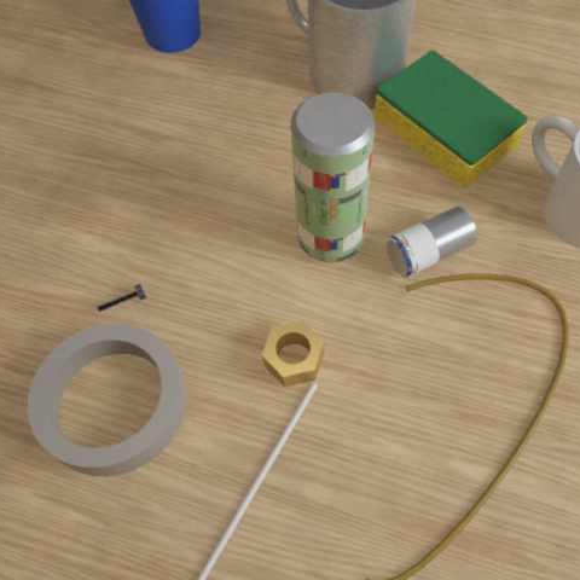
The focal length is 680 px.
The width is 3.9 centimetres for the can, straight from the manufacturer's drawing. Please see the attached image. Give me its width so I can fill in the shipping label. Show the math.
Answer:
Actual size ≈ 3.9 cm, as given
So the width is 3.9 cm.
